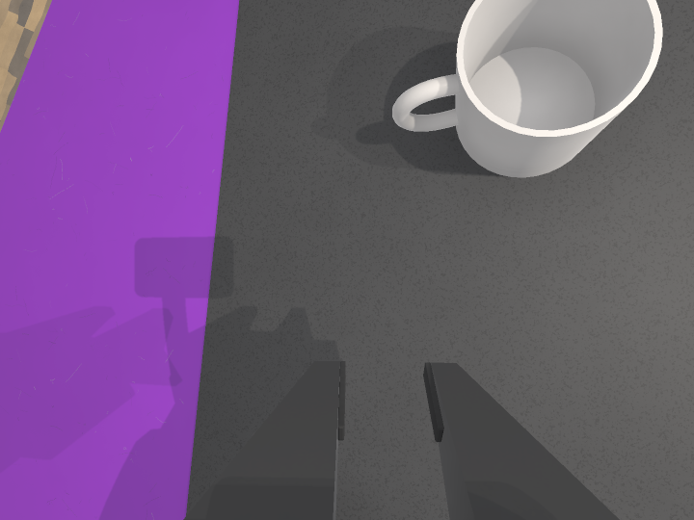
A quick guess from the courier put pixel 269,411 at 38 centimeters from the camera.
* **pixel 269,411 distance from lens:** 29.9 centimeters
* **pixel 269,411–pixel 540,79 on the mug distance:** 28.9 centimeters
